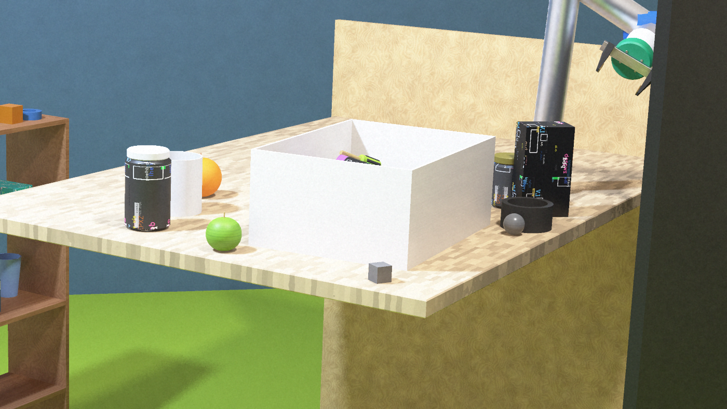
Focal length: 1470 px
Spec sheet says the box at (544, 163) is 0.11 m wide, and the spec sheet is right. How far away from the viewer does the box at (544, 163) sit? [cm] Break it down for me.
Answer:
Physical span ≈ 11.0 cm, as given
Edge pixels: (513, 166), (571, 170)
Span in the image = √((571 - 513)² + (170 - 166)²) = 58 px
Distance from the camera = focal length × physical span / span in the image = 1470 × 11.0 / 58 = 278.8 cm
